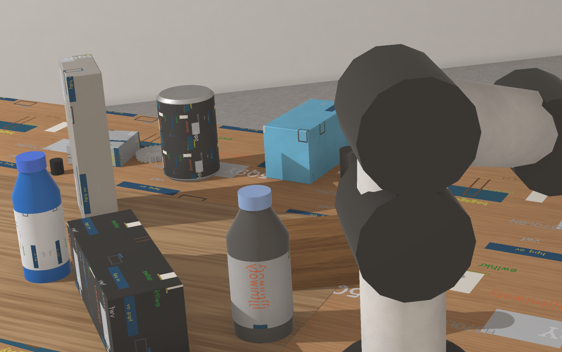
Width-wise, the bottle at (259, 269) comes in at 5.6 cm.
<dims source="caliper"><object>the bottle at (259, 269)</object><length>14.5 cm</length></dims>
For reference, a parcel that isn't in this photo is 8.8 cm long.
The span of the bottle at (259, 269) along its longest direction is 14.5 cm.
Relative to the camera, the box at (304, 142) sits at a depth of 130 cm.
